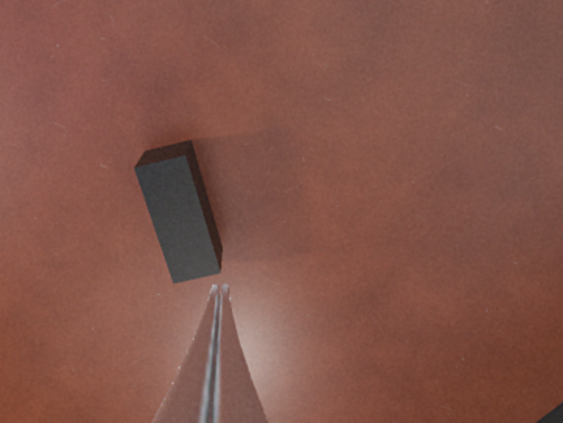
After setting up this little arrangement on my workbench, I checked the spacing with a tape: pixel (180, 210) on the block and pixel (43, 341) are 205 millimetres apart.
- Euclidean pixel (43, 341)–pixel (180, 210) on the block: 205 millimetres
